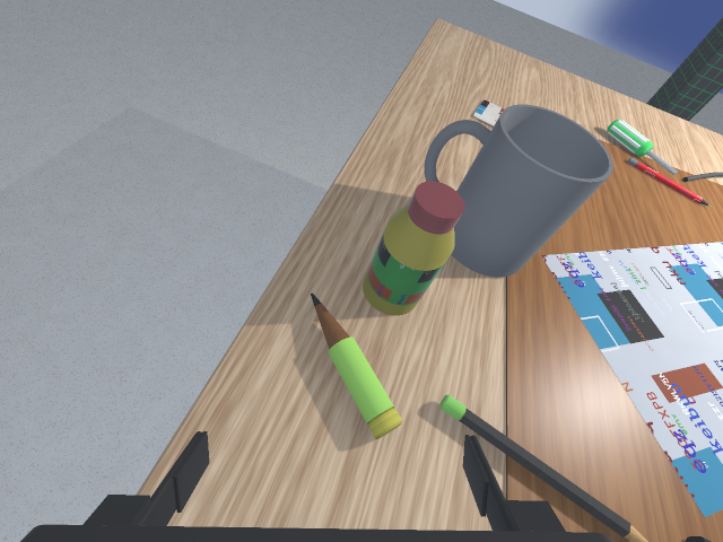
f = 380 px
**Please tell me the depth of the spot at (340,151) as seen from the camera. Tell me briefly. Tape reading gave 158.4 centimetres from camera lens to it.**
From what you told me, 158.4 centimetres.

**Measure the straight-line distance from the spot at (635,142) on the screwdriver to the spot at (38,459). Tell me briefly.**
Straight line: 115.1 centimetres.

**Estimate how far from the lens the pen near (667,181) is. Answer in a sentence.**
The depth is 41.7 centimetres.

